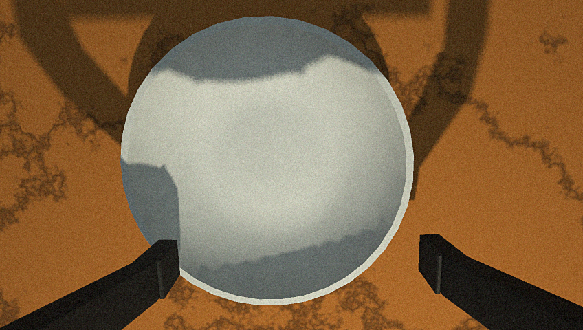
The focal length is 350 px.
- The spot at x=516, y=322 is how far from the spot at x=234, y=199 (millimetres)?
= 125
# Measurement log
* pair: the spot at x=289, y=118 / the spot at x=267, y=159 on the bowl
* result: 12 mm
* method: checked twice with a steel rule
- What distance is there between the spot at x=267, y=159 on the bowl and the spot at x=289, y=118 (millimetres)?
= 12
